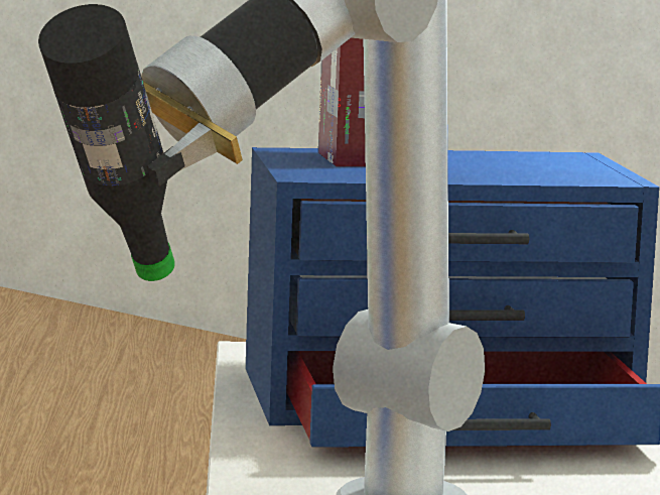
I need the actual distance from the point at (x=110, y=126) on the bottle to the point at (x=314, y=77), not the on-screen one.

approx. 3.85 meters

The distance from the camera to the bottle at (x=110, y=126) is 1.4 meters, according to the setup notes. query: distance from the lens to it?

1.4 meters

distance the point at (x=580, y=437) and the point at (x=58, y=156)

approx. 3.81 meters

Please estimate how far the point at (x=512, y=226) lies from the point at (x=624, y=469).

approx. 0.28 meters

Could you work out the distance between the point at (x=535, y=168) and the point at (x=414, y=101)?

approx. 0.57 meters

